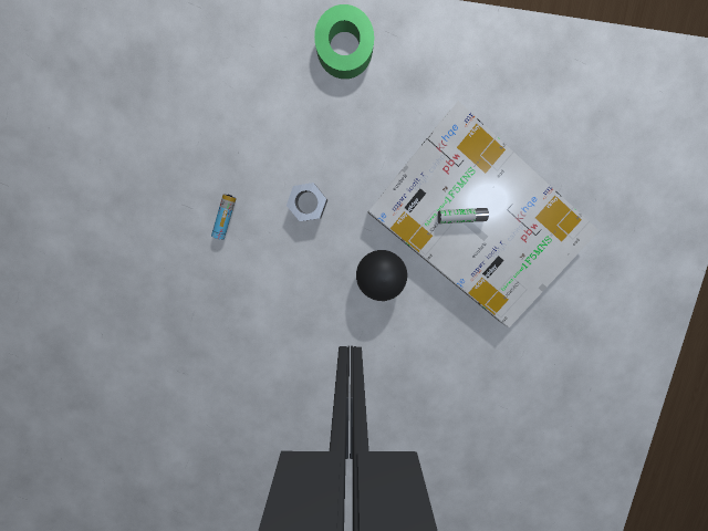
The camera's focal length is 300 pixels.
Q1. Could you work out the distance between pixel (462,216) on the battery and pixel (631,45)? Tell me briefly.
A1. Roughly 10.4 inches.

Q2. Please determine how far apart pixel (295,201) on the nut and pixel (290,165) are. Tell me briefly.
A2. Straight line: 1.7 inches.

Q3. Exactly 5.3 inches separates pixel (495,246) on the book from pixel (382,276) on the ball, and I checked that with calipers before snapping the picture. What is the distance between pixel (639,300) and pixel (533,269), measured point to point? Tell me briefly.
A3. It comes to 6.4 inches.

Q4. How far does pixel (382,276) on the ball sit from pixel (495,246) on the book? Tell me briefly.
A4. Based on your figure, 5.3 inches.

